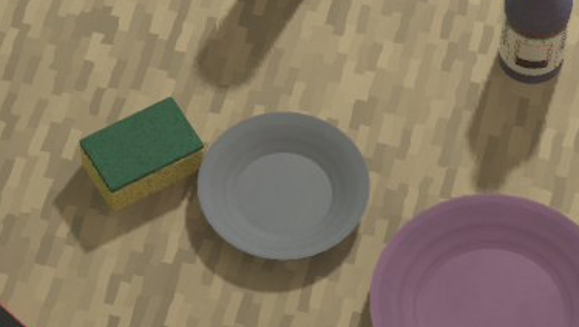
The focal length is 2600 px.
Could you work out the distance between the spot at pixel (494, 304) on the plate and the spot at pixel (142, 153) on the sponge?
~34 centimetres
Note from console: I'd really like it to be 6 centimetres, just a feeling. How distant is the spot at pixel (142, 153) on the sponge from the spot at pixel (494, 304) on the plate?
~34 centimetres
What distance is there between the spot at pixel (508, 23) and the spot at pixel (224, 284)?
~35 centimetres
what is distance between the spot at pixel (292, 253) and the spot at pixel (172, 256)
~11 centimetres
